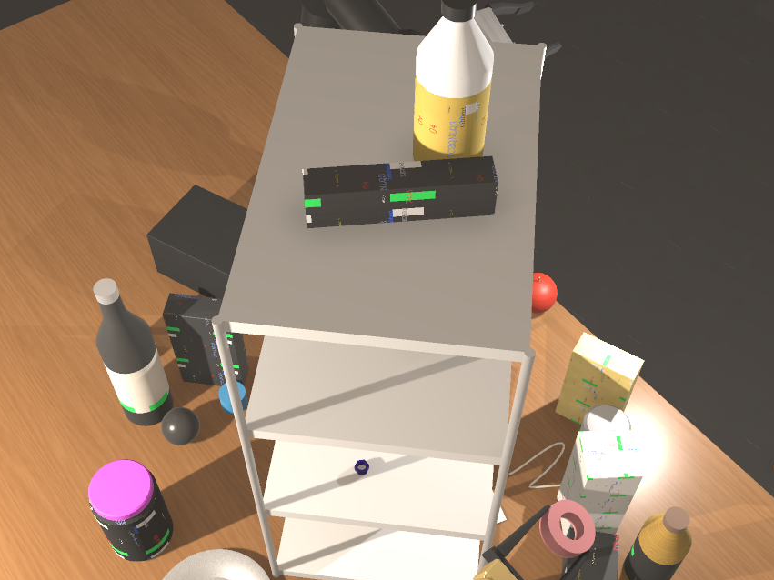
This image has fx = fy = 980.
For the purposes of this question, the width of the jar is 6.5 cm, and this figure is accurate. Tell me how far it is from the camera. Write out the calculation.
True span = 6.5 cm (given)
Endpoints: (100, 525), (161, 495)
Span in pixels = √((161 - 100)² + (525 - 495)²) = 68 px
Depth = focal length · true span / span in pixels = 980 · 6.5 / 68 = 93.7 cm
